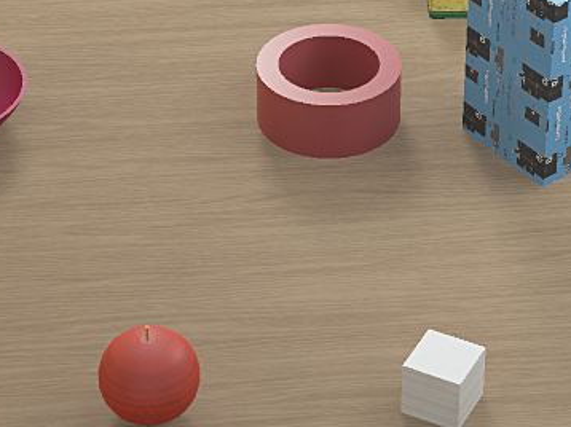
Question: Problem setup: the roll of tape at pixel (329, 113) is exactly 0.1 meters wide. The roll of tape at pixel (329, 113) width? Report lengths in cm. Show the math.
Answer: Real span ≈ 10.0 cm, as given
Answer: 10.0 cm
